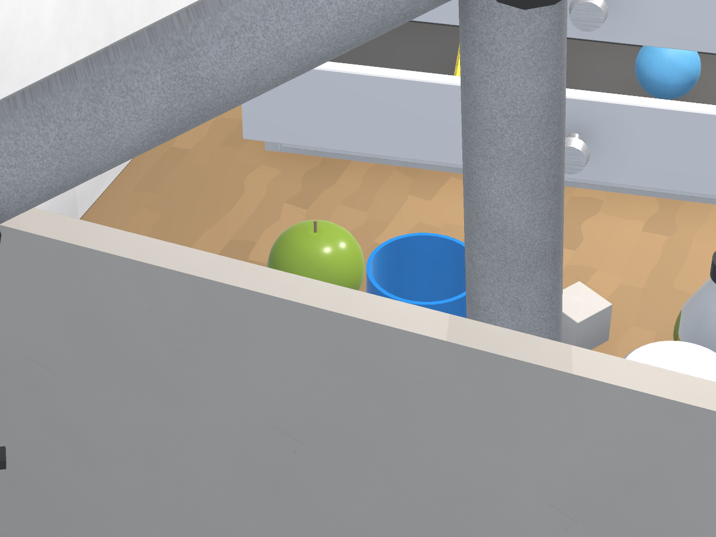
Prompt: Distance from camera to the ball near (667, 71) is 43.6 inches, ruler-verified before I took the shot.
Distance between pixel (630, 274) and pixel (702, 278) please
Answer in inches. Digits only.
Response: 1.7

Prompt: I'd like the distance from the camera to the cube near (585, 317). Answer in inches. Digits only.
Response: 41.4

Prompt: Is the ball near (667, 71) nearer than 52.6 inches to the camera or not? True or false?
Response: true

